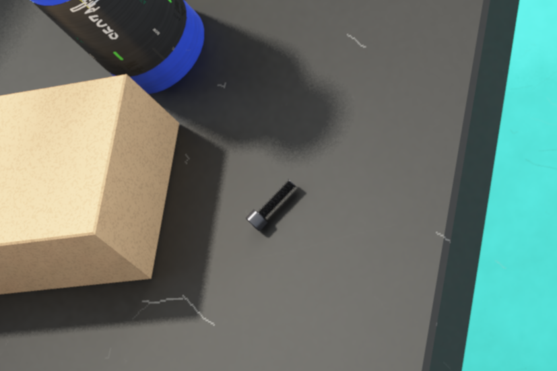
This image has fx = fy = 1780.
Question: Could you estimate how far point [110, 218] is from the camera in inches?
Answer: roughly 27.6 in

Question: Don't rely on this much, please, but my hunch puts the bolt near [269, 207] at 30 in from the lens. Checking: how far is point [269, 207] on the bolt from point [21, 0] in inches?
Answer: roughly 8.1 in

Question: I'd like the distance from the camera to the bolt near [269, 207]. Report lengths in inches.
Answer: roughly 27.7 in

